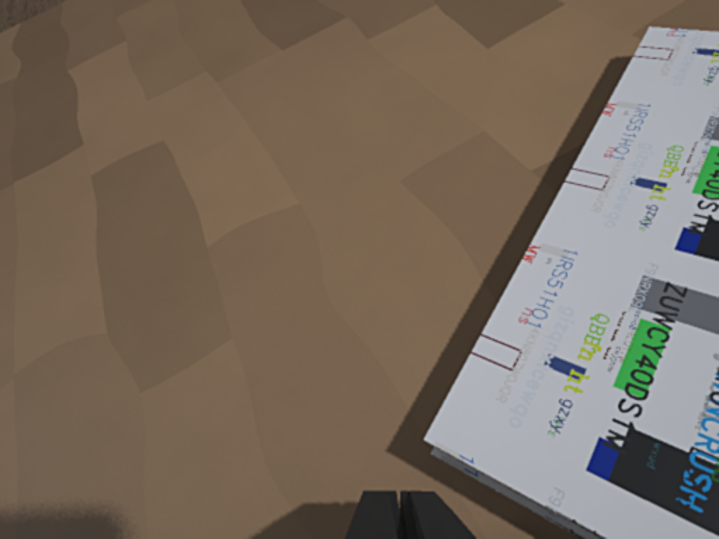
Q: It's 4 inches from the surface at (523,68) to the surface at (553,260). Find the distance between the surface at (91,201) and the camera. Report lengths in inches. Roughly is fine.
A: The camera is 9 inches from the surface at (91,201).
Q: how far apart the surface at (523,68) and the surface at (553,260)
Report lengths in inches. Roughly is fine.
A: From what you told me, 4 inches.
